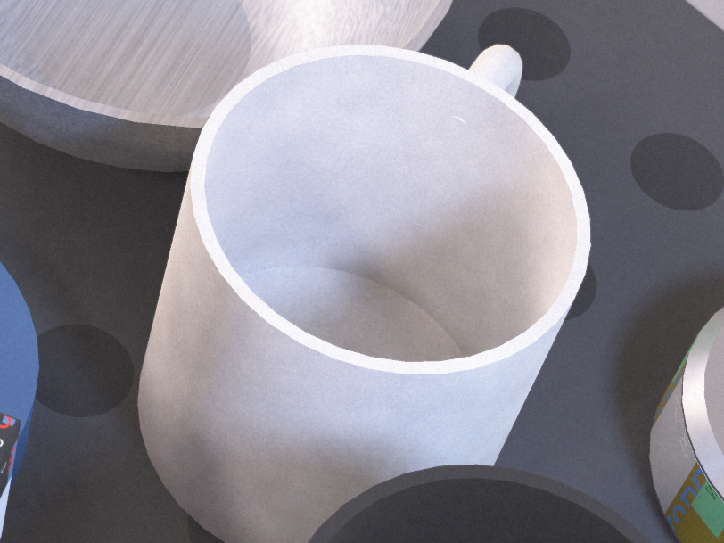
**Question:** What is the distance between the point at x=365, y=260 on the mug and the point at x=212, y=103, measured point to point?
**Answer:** 64 mm

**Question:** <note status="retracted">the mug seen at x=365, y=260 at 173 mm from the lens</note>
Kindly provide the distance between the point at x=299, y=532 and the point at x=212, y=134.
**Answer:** 95 mm

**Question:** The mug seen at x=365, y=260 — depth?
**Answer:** 600 mm

